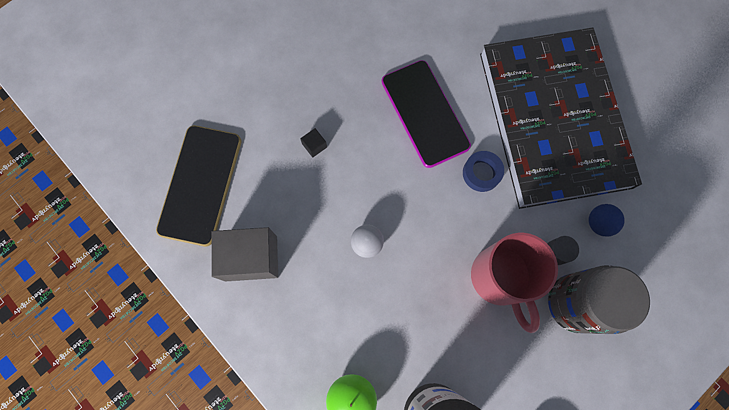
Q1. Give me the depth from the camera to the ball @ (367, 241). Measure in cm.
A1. ~65.6 cm

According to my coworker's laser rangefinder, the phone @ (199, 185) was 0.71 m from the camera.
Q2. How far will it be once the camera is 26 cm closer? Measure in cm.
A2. 45 cm

